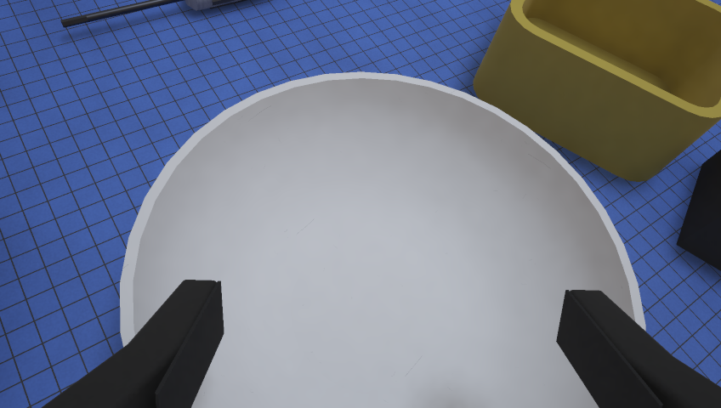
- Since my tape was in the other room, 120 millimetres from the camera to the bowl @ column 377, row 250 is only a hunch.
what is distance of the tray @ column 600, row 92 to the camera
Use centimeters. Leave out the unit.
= 20.1
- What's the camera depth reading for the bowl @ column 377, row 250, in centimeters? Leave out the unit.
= 18.4
